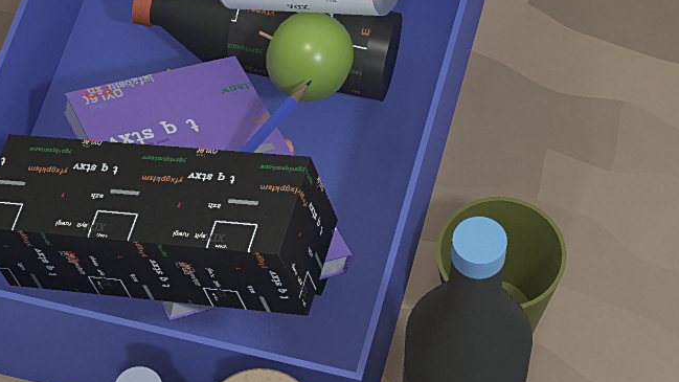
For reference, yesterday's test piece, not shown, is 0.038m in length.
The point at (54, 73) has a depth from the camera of 1.61m.
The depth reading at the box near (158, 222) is 1.35m.
